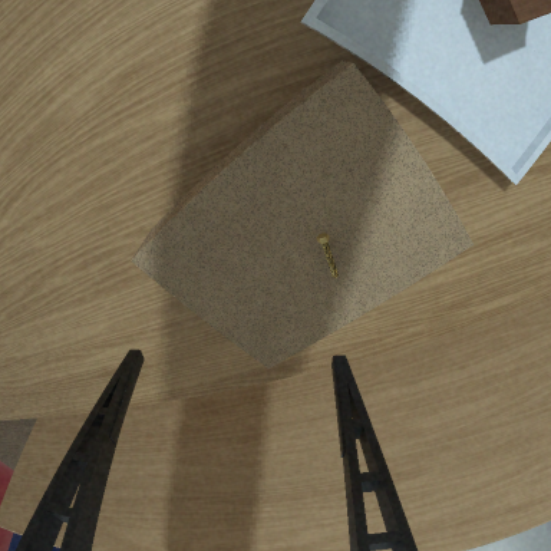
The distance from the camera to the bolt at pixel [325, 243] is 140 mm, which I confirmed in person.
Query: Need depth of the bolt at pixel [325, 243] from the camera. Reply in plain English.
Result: Depth: 140 mm.
